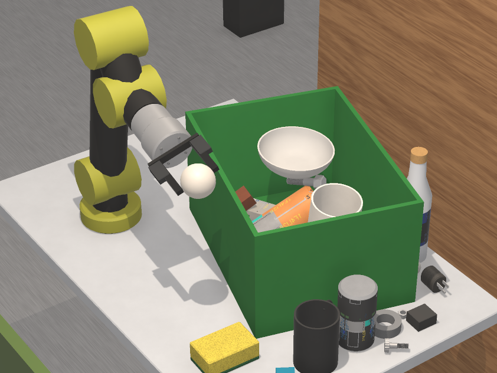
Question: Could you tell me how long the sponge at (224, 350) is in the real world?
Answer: ~0.11 m

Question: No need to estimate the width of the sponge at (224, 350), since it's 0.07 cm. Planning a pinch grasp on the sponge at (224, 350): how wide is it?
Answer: About 0.07 m, going by the photo. Is 0.07 cm a typo?

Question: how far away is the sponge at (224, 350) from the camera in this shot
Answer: ~2.14 m

